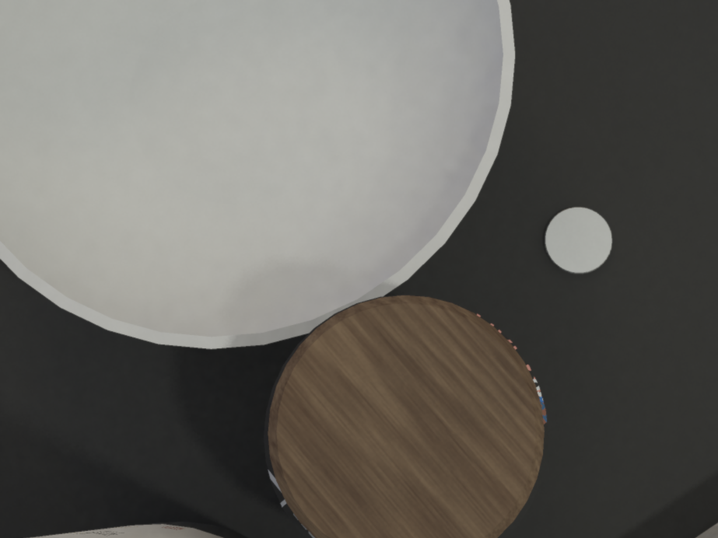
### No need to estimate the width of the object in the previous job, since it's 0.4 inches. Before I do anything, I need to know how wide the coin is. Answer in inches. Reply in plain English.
Somewhere near 0.7 inches.

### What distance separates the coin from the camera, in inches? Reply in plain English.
16.6 inches, roughly.

